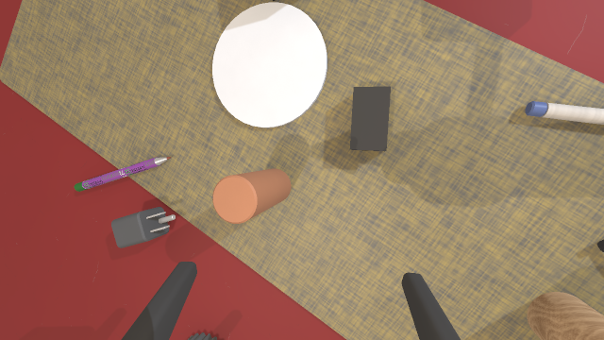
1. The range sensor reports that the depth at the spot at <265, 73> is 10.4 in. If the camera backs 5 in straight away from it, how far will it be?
15.4 in
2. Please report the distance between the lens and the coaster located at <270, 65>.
10.3 in
